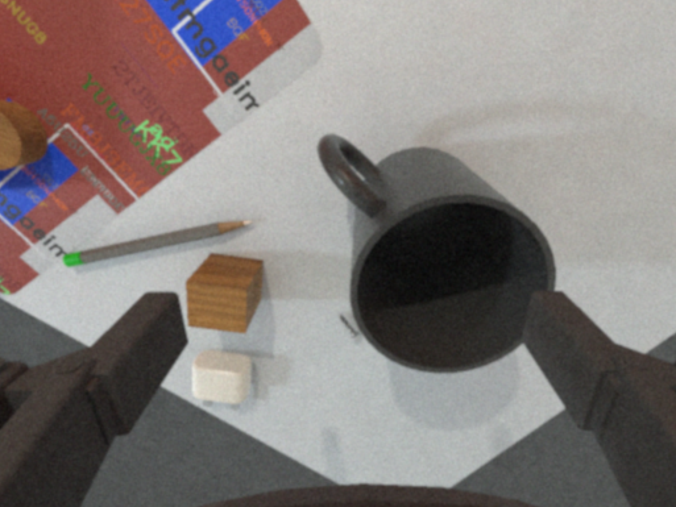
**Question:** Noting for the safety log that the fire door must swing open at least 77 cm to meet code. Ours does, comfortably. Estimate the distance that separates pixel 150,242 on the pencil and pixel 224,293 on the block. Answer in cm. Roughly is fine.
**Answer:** 7 cm

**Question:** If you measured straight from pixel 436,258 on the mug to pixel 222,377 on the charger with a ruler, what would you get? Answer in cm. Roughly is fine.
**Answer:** 18 cm

